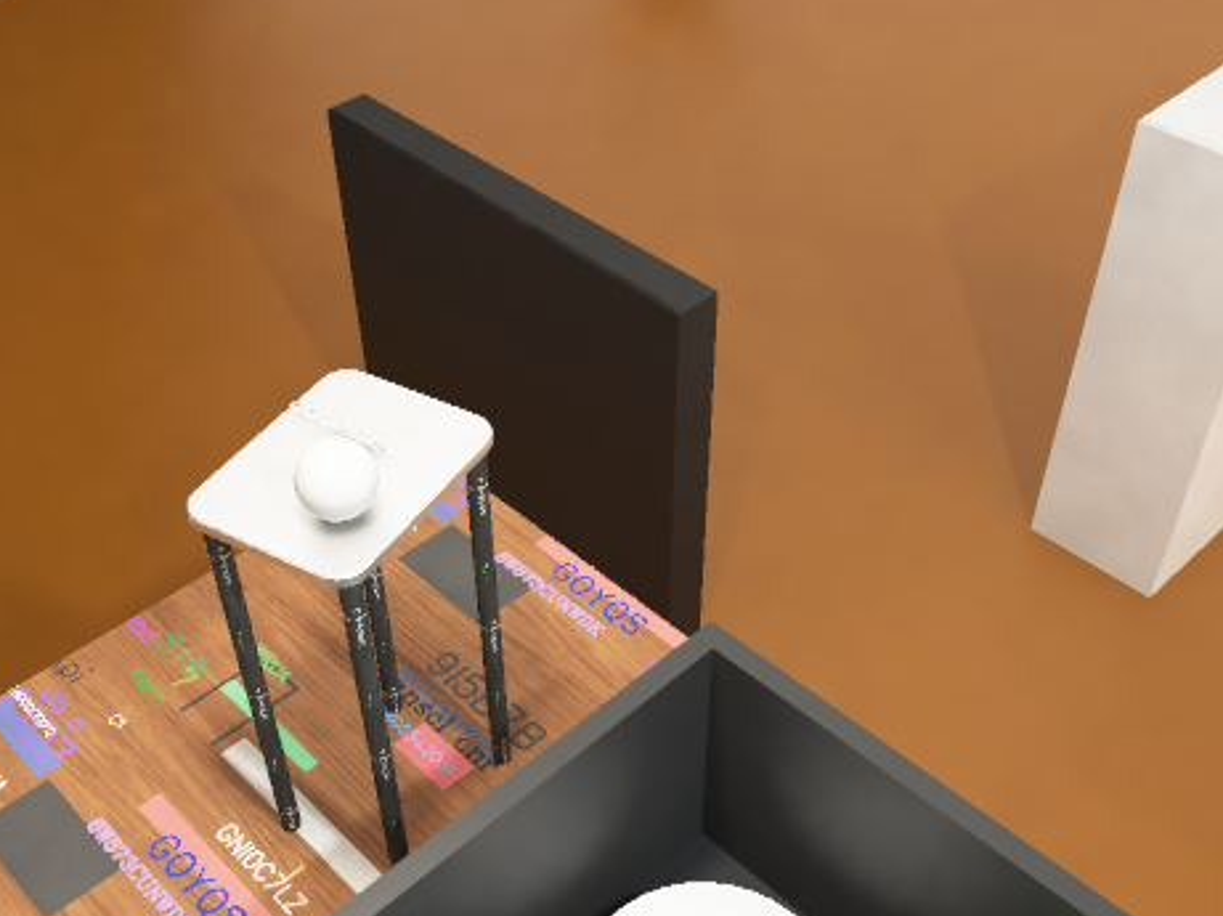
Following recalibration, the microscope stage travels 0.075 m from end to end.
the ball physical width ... 0.038 m
